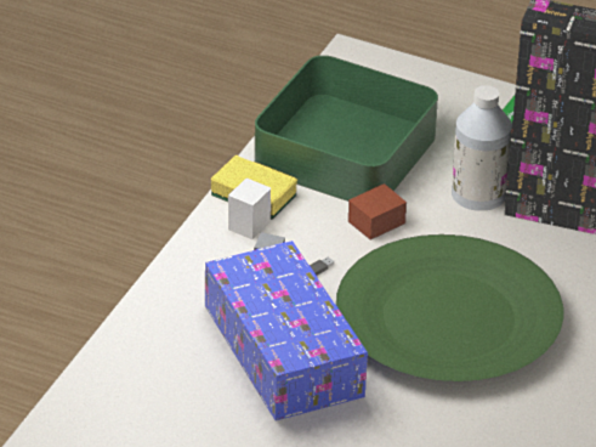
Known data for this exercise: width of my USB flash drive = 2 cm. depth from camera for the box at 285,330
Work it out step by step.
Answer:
Actual span ≈ 12.8 cm
Opposite edges: (237, 359), (332, 300)
Span in pixels = √((332 − 237)² + (359 − 300)²) = 112 px
Focal length ≈ 2970 px
Depth = focal length × actual span ÷ span in pixels = 2970 × 12.8 ÷ 112 = 339.4 cm
